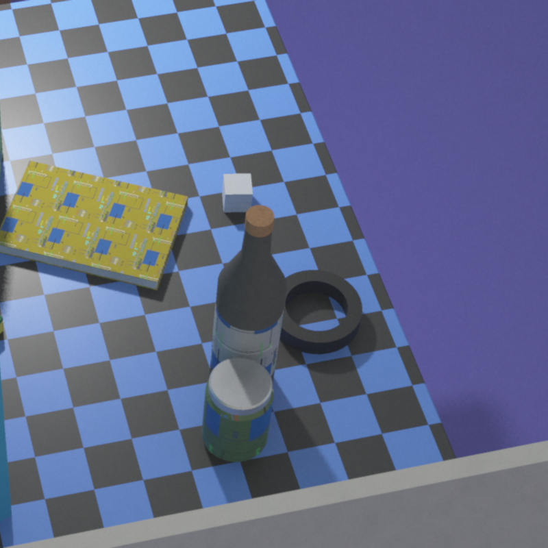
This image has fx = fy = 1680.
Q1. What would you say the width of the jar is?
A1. 0.07 m

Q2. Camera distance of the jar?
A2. 1.83 m

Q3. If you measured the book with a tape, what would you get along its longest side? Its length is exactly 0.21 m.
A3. 0.21 m

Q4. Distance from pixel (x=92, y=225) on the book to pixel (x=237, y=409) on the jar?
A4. 0.38 m

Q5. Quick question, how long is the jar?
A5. 0.12 m

